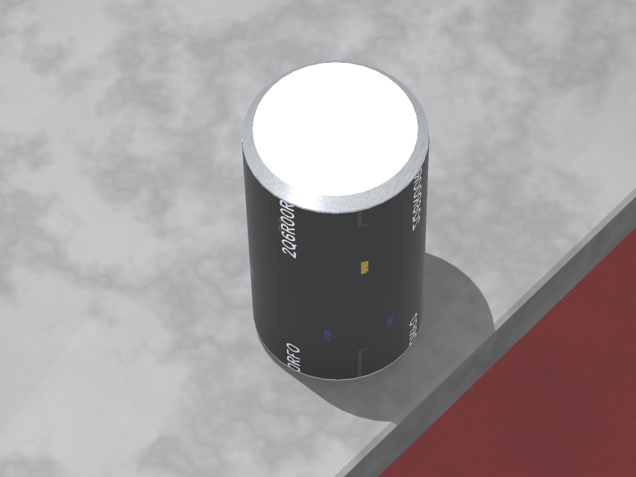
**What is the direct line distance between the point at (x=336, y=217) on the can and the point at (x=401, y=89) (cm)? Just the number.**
5.5

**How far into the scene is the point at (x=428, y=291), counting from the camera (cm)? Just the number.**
101.4

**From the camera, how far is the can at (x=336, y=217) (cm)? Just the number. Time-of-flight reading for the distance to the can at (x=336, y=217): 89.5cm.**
89.5

